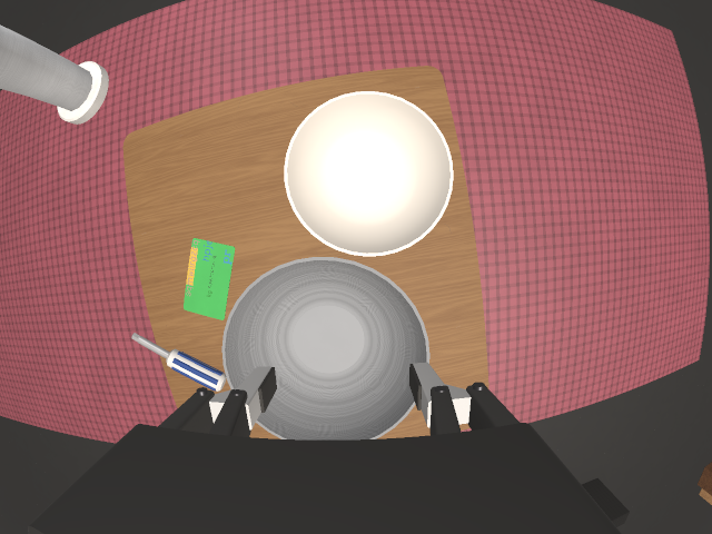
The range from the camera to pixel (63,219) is 35.6 centimeters.
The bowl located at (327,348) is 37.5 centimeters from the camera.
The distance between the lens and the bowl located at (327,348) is 37.5 centimeters.
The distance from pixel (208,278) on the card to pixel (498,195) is 34.2 centimeters.
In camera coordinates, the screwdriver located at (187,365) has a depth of 35.5 centimeters.
